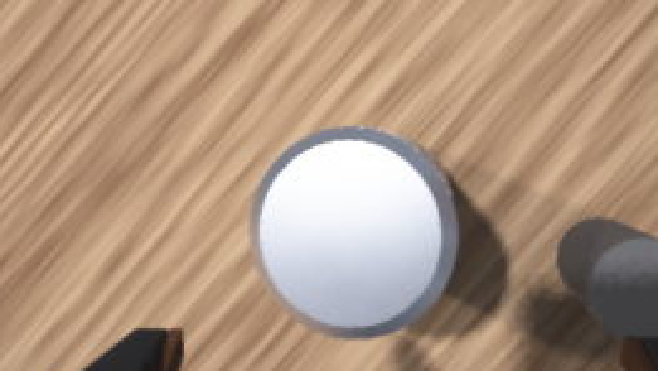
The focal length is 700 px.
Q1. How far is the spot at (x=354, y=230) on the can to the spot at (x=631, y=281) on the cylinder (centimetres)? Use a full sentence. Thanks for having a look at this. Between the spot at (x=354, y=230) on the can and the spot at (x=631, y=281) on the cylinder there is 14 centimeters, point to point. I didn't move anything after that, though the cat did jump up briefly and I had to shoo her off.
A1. The Euclidean distance from the spot at (x=354, y=230) on the can to the spot at (x=631, y=281) on the cylinder measures 14 centimeters.

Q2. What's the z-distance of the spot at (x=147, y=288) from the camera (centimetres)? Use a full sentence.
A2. The camera is separated from the spot at (x=147, y=288) by 43.2 centimeters.

